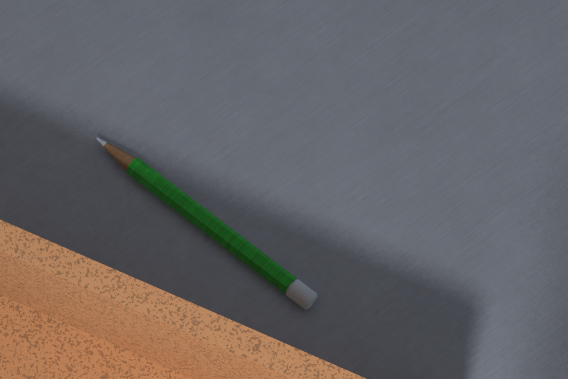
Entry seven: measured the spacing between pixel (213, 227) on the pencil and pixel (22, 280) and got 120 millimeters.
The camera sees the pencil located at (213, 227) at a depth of 1217 millimeters.
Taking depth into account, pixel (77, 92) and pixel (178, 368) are 166 millimeters apart.
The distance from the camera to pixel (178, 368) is 1189 millimeters.
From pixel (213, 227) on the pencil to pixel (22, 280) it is 120 millimeters.
